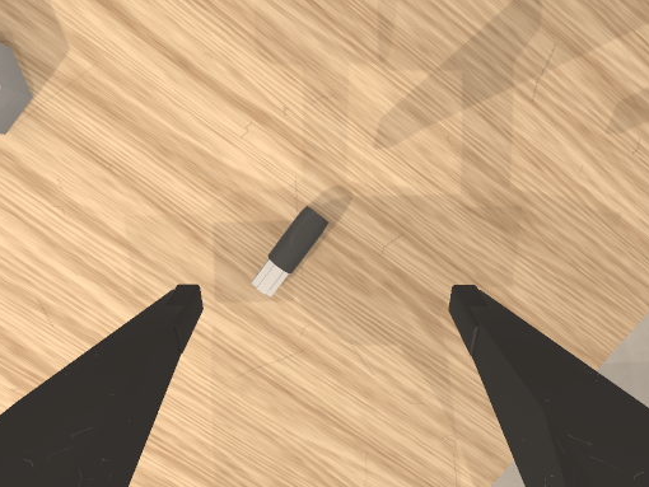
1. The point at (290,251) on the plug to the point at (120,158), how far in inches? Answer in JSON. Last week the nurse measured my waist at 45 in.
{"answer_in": 3.6}
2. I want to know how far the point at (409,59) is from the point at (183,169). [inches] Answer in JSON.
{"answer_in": 4.6}
